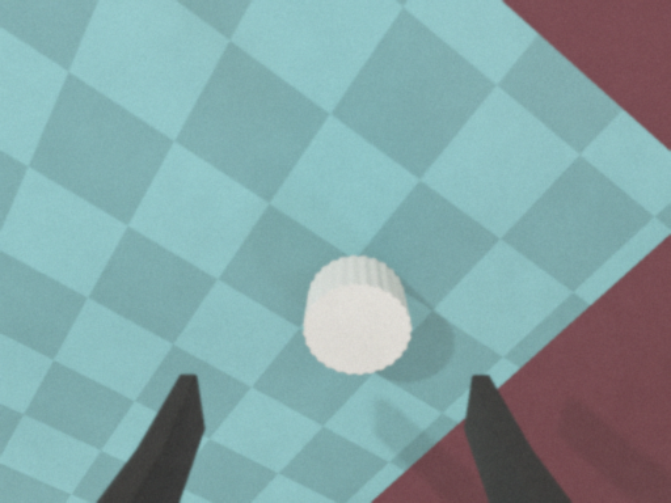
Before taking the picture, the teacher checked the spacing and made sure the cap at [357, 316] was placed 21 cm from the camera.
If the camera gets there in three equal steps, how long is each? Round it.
7 cm
